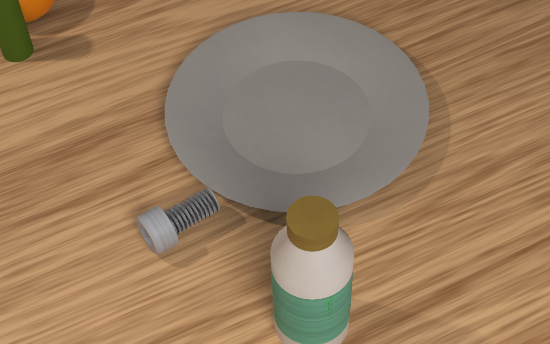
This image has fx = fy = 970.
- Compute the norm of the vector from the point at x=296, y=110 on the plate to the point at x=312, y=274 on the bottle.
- 22.3 centimetres
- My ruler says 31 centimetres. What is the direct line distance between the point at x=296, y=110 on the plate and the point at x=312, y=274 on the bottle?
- 31 centimetres
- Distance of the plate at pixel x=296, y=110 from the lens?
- 105.9 centimetres
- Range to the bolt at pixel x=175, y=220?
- 94.4 centimetres
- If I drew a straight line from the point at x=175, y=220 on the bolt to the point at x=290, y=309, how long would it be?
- 17.2 centimetres
